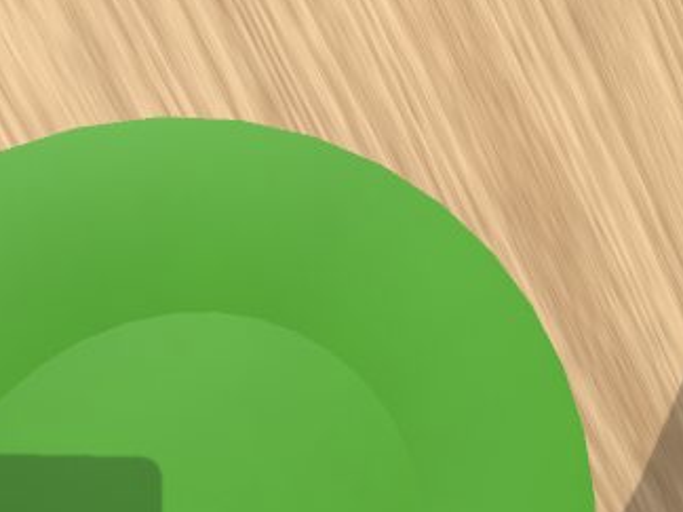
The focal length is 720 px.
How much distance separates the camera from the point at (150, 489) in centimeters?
~18.4 centimetres

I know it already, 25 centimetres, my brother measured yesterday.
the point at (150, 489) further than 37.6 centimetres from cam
nope

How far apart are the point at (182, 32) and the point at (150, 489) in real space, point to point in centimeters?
~16.4 centimetres

